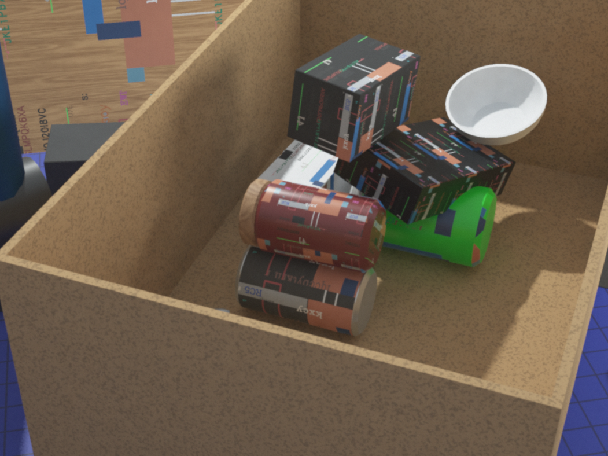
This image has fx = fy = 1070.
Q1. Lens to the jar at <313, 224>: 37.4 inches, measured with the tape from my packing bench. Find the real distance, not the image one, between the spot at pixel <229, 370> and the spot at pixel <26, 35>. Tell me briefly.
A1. 37.1 inches

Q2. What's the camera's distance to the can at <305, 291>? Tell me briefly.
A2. The depth is 38.7 inches.

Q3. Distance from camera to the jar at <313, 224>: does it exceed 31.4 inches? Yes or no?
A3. Yes.

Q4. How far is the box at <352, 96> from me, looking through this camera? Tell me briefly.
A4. The camera is 37.7 inches from the box at <352, 96>.

